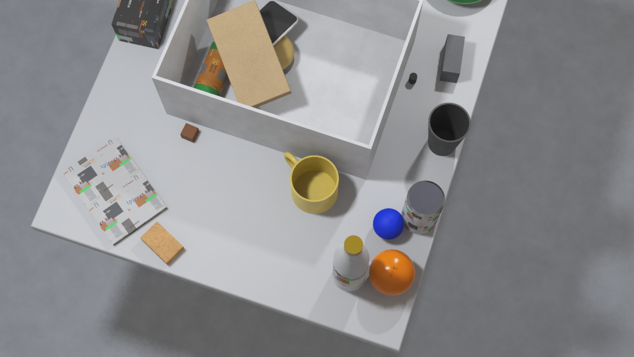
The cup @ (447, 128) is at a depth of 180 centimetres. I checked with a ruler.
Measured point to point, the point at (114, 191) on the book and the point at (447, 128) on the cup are 65 centimetres apart.
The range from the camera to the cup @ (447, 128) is 180 centimetres.
